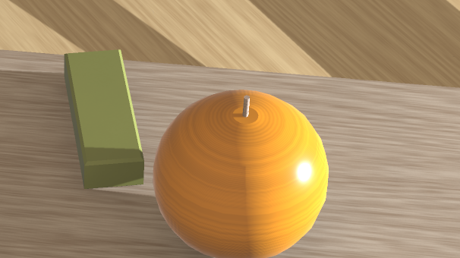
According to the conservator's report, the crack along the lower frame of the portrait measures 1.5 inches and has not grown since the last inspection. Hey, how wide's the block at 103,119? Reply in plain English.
1.2 inches
